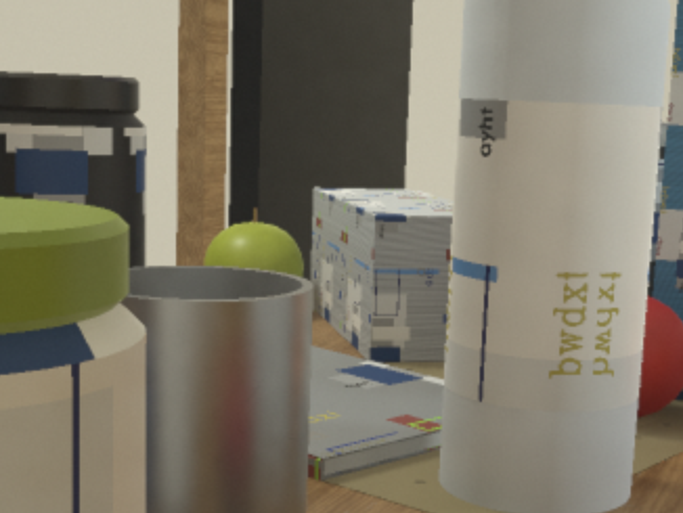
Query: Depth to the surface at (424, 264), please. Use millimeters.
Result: 678mm.
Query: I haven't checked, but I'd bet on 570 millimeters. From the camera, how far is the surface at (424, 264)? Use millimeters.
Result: 678mm.
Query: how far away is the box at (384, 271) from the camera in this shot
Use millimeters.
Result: 674mm.
